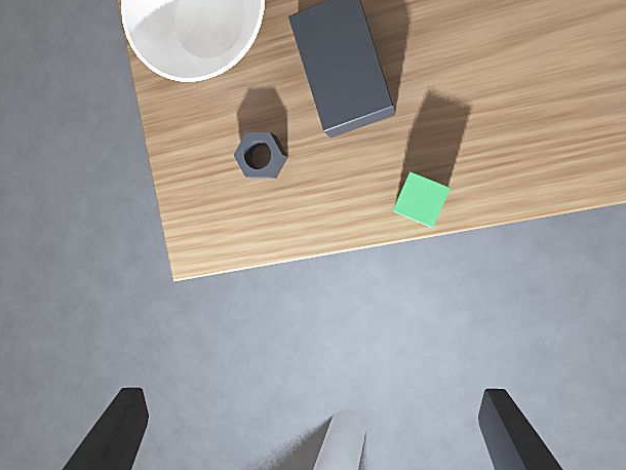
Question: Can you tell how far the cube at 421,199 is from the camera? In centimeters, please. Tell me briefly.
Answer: Close to 34.6 centimetres.

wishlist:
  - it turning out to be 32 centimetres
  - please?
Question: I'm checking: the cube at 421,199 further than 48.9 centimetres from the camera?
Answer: No

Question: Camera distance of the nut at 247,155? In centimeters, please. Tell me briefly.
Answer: About 39.8 centimetres.

